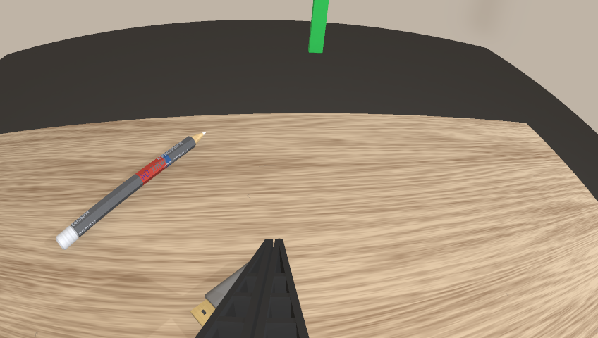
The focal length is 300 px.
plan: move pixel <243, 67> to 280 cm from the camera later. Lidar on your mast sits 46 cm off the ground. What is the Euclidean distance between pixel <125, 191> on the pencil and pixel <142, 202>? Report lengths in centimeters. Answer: 1.2 cm
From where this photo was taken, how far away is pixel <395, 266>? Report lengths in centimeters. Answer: 13.9 cm
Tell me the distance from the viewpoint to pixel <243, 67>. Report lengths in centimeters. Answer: 261.3 cm
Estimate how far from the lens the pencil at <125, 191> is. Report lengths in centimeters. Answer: 15.2 cm
